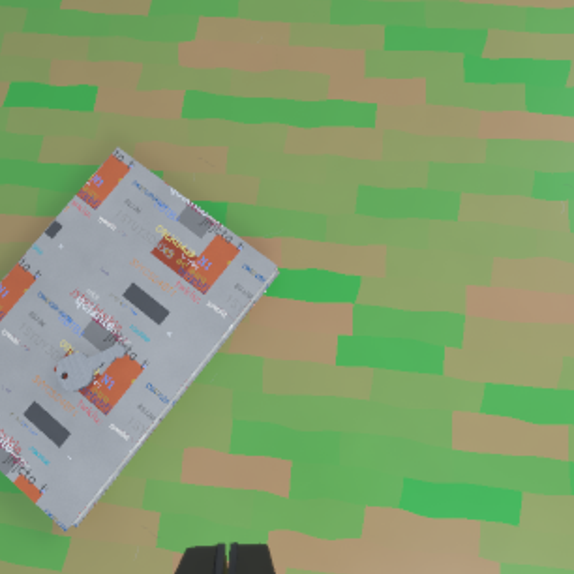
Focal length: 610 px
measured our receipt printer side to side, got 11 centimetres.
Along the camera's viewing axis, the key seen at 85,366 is 33.7 centimetres out.
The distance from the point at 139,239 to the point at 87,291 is 4.2 centimetres.
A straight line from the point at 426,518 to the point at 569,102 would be 25.6 centimetres long.
